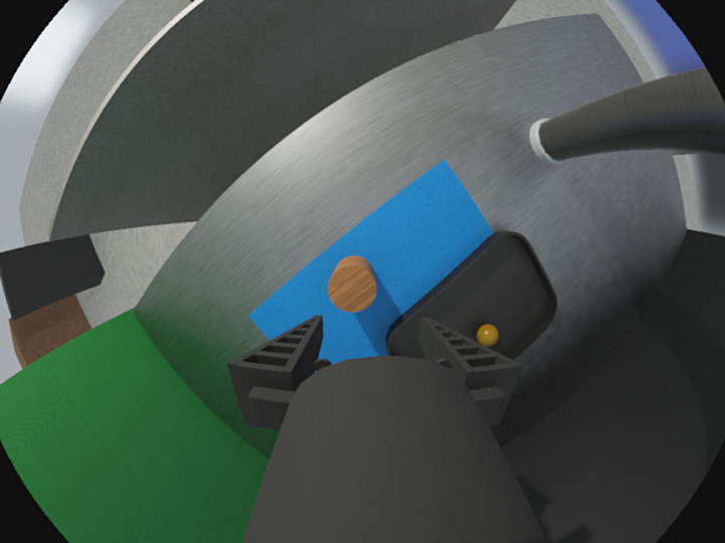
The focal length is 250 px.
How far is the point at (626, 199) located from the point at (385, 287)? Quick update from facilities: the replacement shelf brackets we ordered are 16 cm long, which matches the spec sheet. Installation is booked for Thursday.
Approx. 66 cm.
